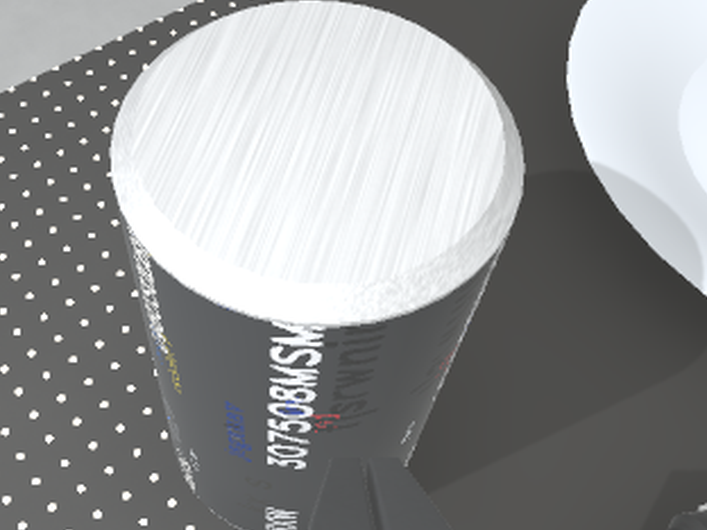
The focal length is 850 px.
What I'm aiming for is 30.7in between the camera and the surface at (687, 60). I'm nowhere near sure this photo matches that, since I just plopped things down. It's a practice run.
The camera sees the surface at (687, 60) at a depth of 12.8in.
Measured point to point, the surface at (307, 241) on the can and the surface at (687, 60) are 9.7in apart.
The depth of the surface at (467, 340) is 10.1in.
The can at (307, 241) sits 4.8in from the camera.
